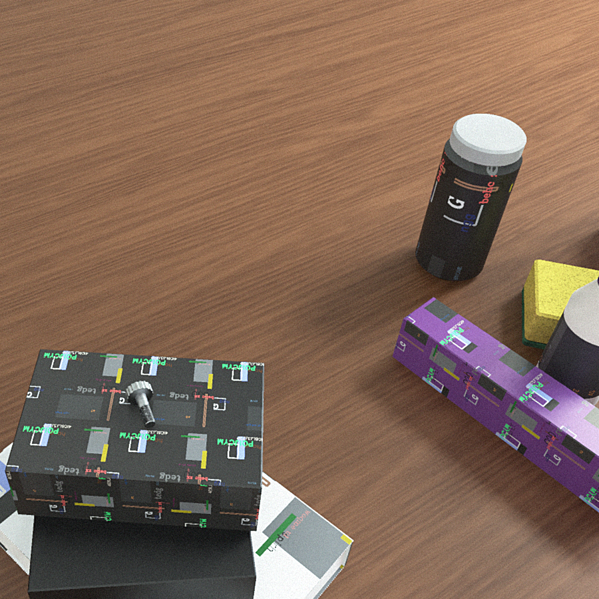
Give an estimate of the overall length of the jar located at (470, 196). 14.3 cm
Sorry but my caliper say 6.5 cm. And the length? 6.5 cm
